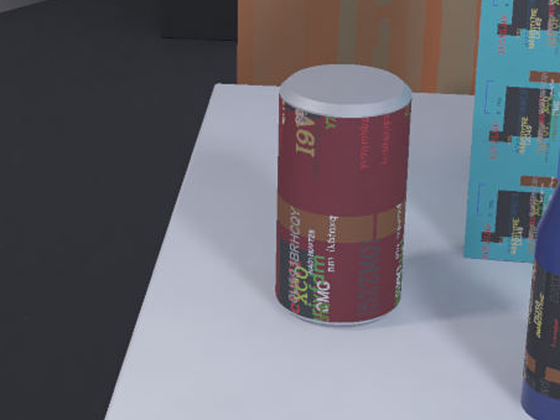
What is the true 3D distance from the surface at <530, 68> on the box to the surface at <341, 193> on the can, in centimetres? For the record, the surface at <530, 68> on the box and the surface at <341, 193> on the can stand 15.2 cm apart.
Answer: 15.2
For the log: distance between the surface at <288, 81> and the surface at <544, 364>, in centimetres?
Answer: 21.4
